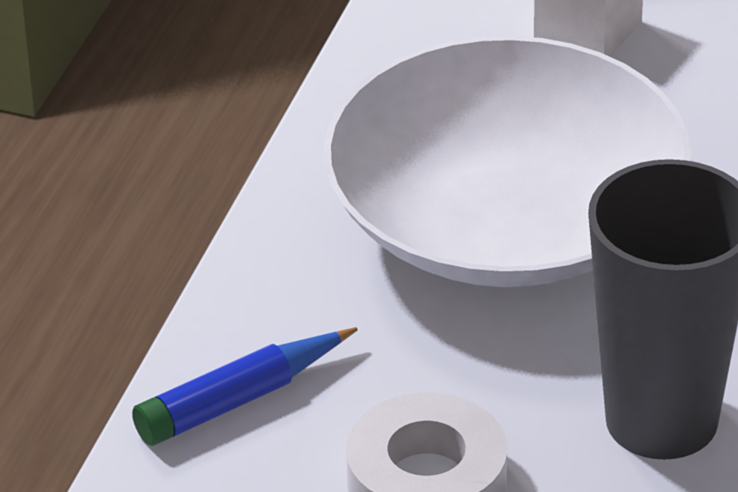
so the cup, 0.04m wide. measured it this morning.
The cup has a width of 0.04m.
